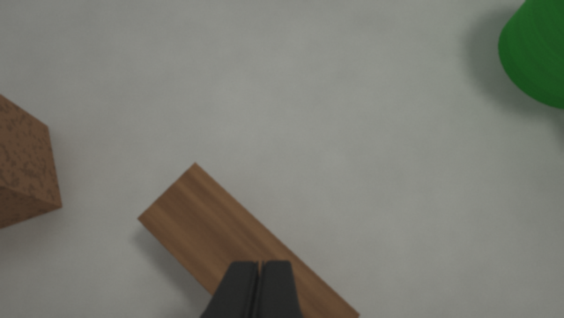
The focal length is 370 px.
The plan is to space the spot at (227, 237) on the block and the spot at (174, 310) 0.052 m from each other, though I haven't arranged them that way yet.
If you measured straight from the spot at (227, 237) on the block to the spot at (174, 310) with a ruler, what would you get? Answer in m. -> Close to 0.061 m.
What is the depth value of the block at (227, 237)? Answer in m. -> The camera is 0.177 m from the block at (227, 237).
